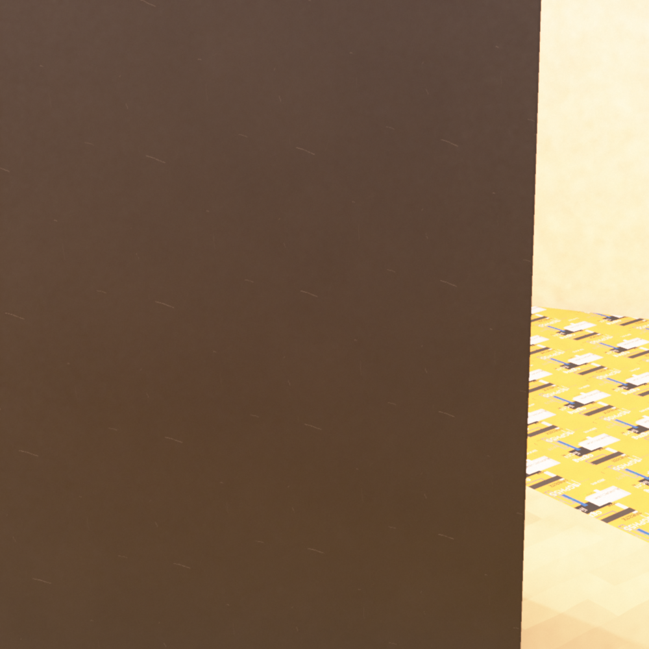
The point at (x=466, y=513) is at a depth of 74 cm.
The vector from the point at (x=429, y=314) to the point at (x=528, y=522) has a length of 41 cm.
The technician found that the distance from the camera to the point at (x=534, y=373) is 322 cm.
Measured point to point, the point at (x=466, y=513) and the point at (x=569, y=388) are 243 cm apart.
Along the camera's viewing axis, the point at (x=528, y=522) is 105 cm out.
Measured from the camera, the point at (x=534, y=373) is 322 cm away.
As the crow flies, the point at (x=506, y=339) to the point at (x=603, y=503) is 189 cm.
